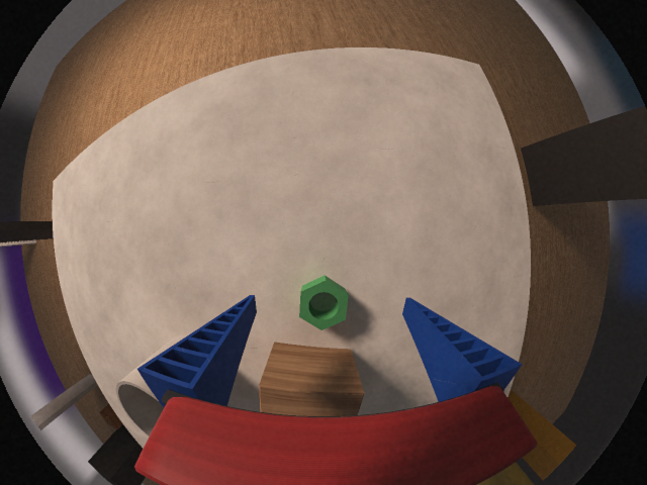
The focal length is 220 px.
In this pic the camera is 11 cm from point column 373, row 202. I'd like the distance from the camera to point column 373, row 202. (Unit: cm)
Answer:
11
